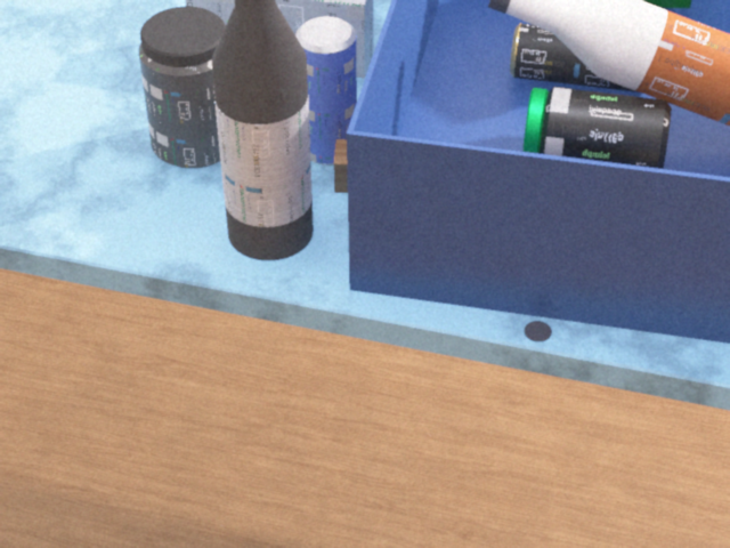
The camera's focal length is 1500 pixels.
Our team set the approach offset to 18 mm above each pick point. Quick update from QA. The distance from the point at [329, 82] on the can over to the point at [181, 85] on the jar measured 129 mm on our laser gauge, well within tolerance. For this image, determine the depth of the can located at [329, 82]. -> 1318 mm.
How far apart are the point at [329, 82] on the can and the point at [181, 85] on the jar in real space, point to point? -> 129 mm.
